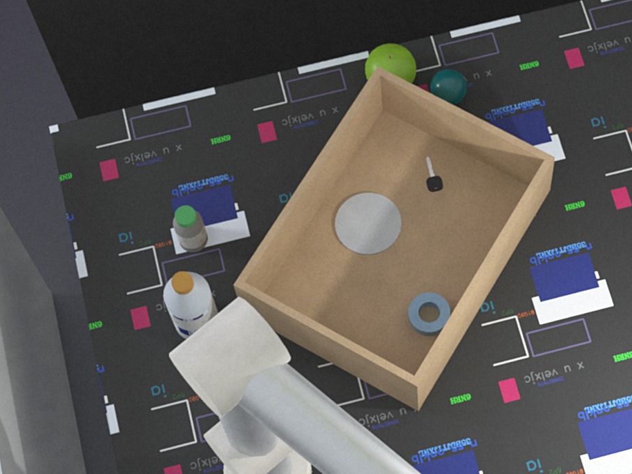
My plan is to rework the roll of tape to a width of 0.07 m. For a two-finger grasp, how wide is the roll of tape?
0.06 m.
